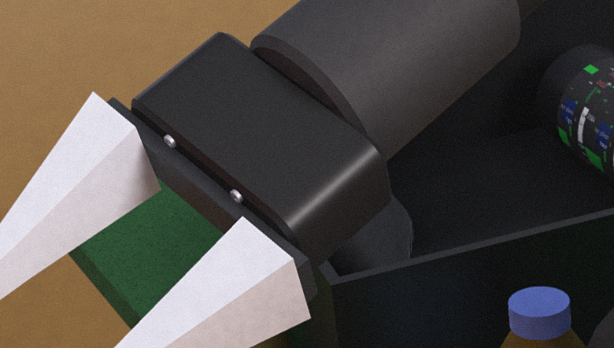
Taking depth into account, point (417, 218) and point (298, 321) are 630 mm apart.
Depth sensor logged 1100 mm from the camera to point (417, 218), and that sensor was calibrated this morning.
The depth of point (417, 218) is 1100 mm.
